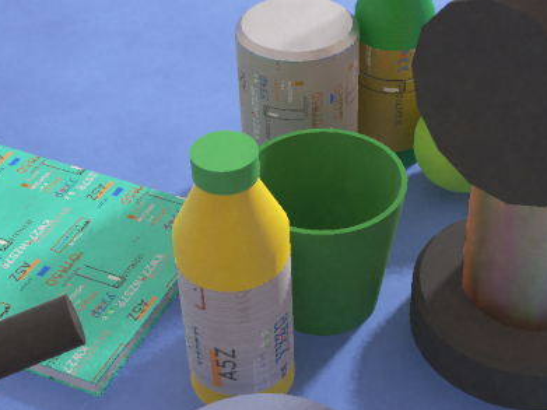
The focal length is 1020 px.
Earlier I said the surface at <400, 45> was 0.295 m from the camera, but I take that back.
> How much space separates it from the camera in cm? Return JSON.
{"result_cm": 60.8}
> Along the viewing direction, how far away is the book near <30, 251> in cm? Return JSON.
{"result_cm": 60.4}
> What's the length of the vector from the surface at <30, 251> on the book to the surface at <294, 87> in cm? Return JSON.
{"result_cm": 18.2}
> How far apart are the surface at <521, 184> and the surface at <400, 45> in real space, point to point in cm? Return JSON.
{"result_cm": 19.9}
